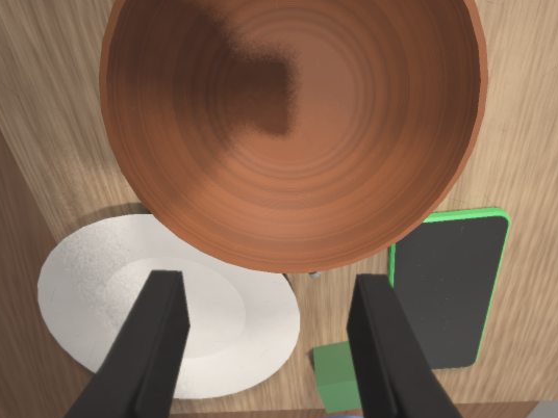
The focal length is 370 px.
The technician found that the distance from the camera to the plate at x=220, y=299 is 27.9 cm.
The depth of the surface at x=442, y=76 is 17.3 cm.
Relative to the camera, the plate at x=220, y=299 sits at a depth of 27.9 cm.
